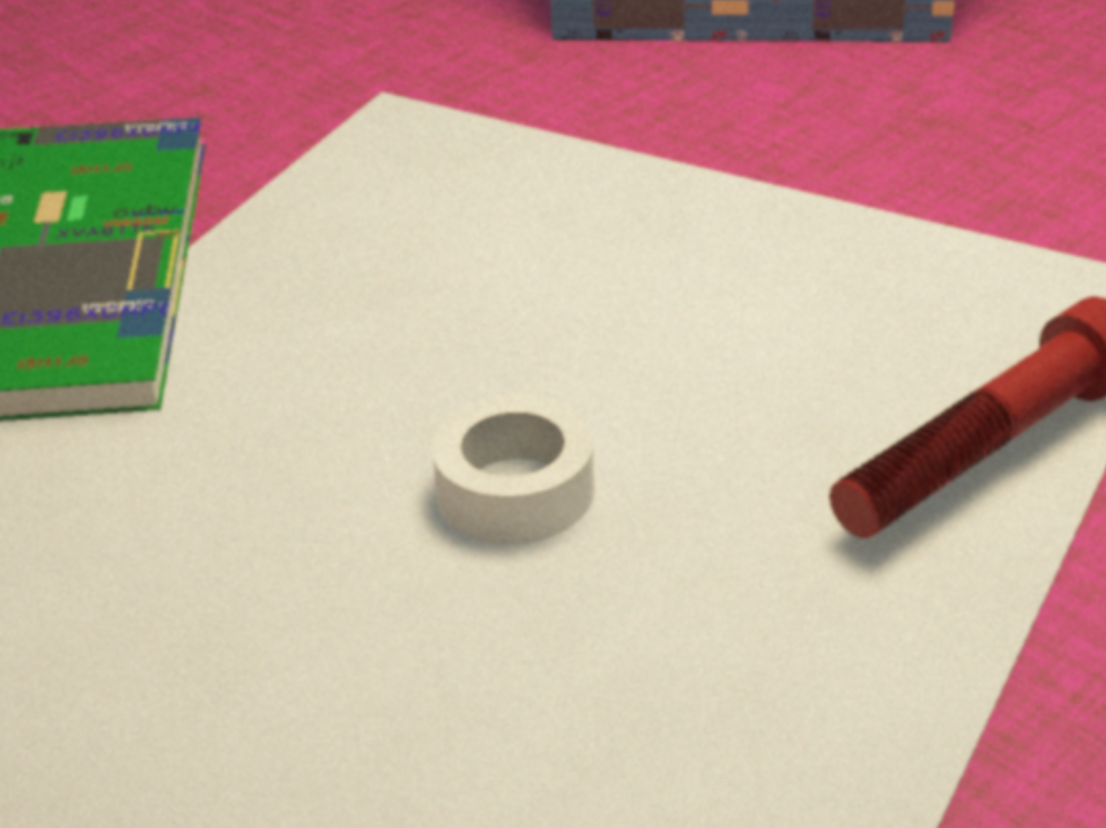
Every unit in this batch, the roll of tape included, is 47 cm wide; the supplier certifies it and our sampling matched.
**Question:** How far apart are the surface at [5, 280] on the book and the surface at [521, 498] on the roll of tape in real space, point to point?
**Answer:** 226mm

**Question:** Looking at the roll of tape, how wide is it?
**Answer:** That 47 cm doesn't fit this picture. I'd estimate 47mm.

